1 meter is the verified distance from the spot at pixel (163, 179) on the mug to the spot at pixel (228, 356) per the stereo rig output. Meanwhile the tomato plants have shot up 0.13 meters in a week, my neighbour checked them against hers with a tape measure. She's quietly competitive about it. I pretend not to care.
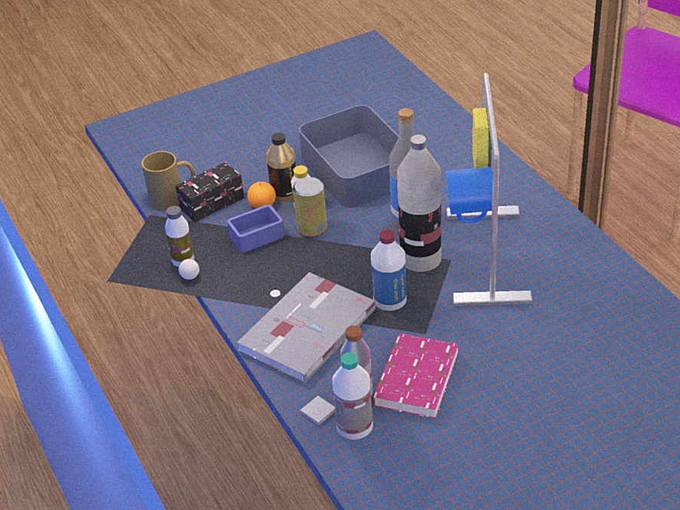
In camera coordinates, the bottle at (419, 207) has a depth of 2.5 meters.
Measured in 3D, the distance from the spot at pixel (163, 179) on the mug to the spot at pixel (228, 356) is 1 meter.
